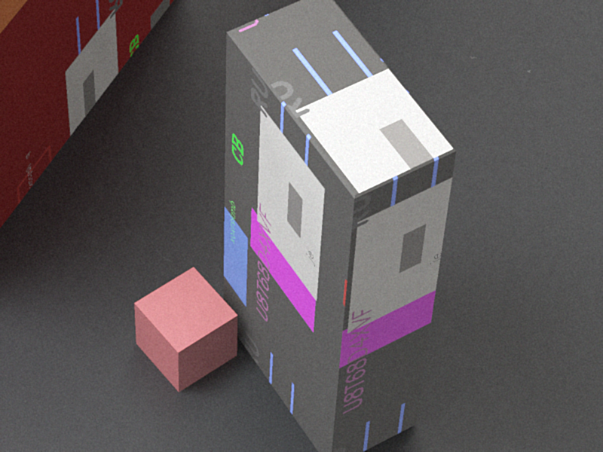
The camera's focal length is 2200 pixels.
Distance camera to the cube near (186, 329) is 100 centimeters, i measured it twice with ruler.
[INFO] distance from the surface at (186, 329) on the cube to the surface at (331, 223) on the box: 15.6 centimeters
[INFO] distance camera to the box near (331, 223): 86.6 centimeters
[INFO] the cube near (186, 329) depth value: 100 centimeters
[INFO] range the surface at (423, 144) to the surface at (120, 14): 29.7 centimeters
